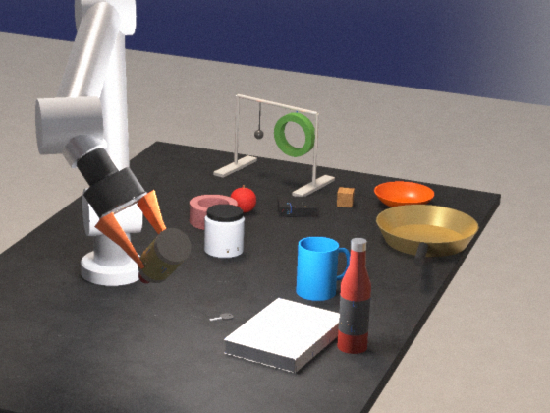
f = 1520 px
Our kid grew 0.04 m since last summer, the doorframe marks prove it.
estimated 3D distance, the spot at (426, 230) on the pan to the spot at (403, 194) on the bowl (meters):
0.23
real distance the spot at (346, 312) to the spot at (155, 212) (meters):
0.45
